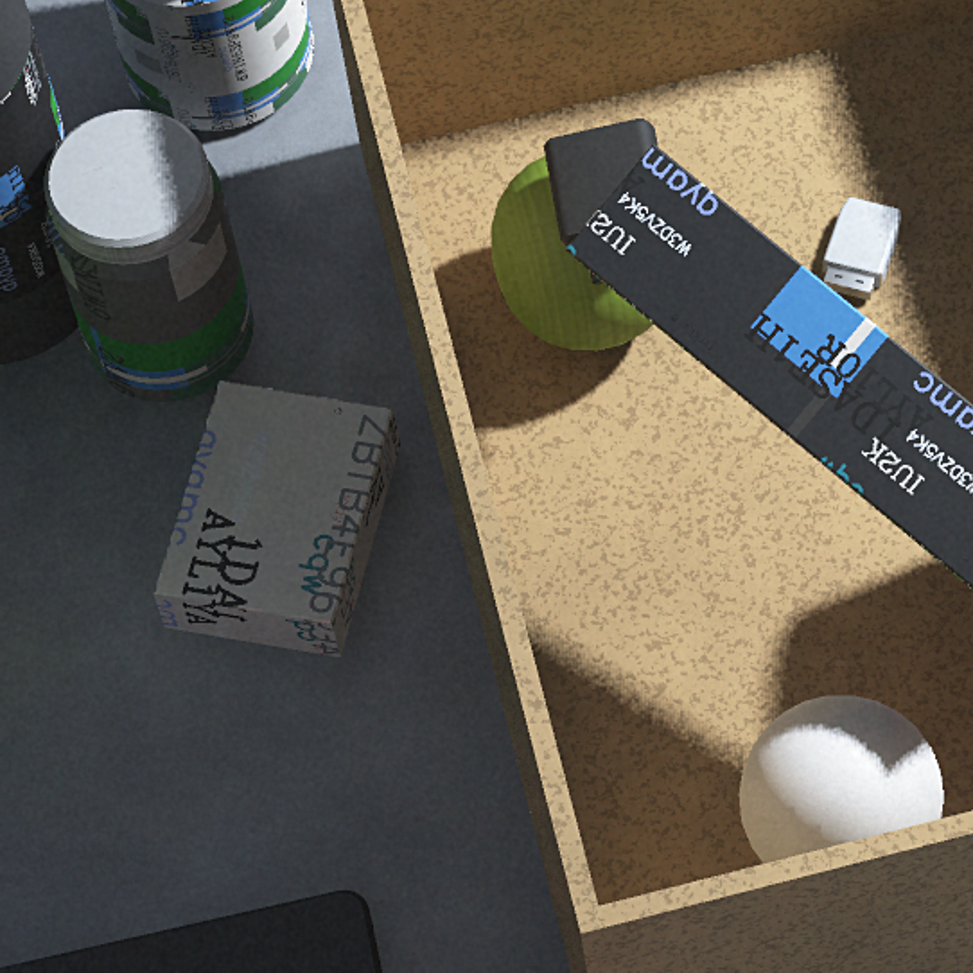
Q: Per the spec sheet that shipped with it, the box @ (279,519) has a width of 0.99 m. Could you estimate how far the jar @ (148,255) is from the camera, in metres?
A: 1.37 m
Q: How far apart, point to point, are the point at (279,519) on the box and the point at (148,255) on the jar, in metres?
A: 0.1 m
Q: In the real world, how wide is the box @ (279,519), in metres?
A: It looks closer to 0.07 m, so I'd double-check that 0.99 m.
